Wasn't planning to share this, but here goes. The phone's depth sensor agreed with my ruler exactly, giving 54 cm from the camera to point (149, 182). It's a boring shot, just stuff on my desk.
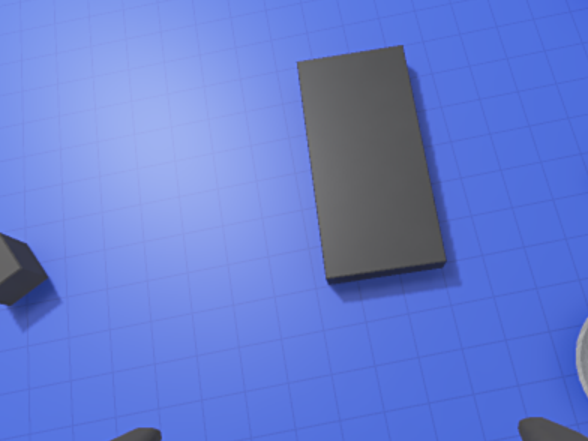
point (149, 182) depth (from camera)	54 cm
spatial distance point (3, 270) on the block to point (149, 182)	14.6 cm
